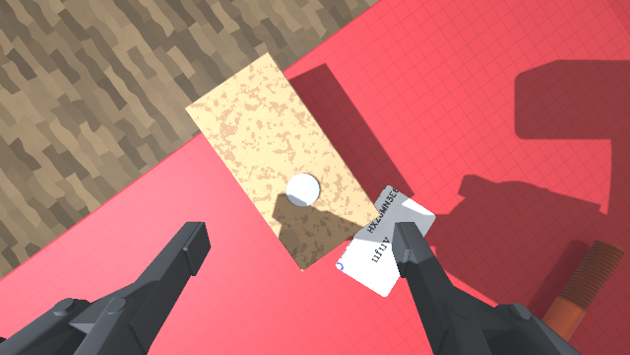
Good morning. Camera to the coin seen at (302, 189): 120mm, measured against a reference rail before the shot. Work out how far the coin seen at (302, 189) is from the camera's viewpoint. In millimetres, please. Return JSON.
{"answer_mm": 120}
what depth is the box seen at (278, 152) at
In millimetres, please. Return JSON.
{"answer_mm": 121}
